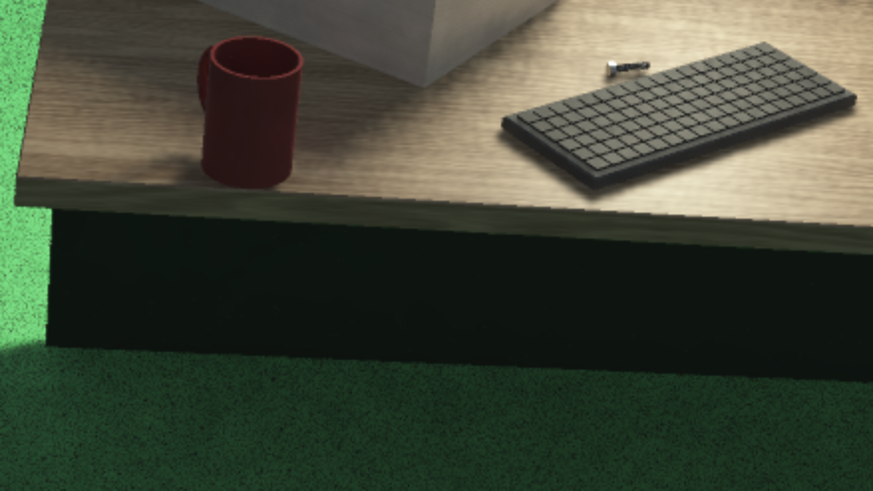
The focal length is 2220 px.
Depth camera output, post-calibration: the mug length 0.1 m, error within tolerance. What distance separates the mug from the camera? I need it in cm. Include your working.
Actual size = 10.0 cm (your figure)
Opposite edges: (249, 36), (249, 187)
Apparent size = 187 - 36 = 151 px
Distance from the camera = focal length * actual size / apparent size = 2220 * 10.0 / 151 = 147.0 cm
